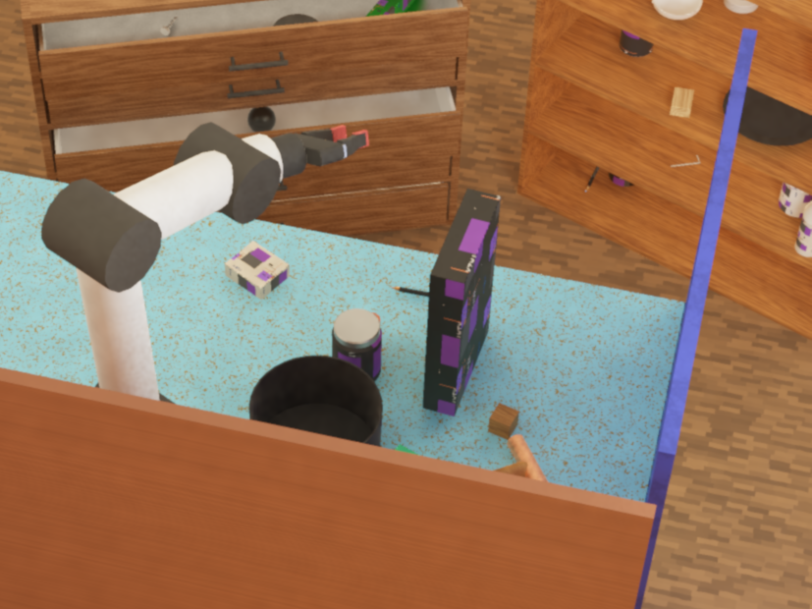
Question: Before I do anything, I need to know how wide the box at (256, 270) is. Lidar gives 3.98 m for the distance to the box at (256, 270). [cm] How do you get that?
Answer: Depth ~ 398.0 cm (your figure)
Edge pixels: (235, 255), (278, 284)
Span in the image = sqrt((278 - 235)**2 + (284 - 255)**2) = 52 px
Focal length ~ 1960 px
Actual span = depth * span in the image / focal length = 398.0 * 52 / 1960 = 10.6 cm
